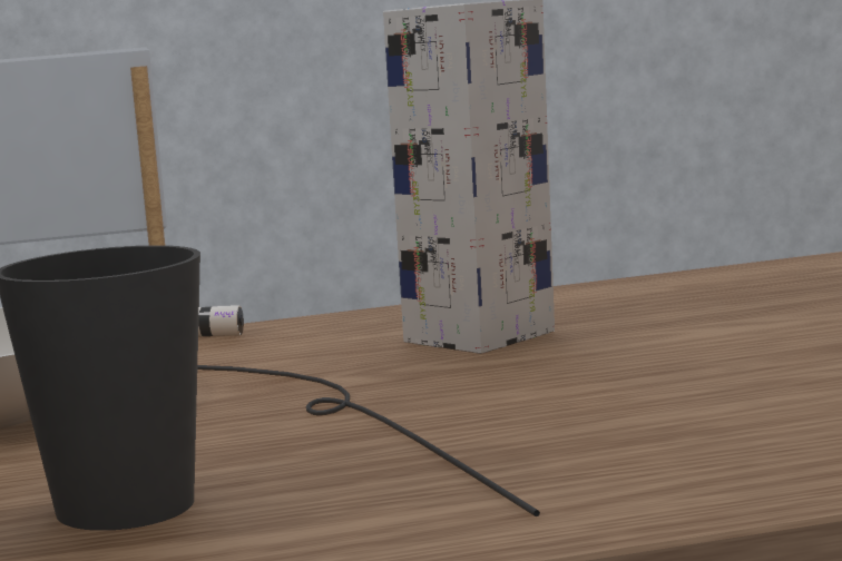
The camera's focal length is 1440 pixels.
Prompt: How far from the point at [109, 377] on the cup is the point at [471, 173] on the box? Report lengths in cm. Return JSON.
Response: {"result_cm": 34.9}

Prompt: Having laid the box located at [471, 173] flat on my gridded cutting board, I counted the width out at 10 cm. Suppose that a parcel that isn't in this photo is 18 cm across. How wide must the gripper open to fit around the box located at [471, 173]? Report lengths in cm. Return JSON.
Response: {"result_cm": 10}

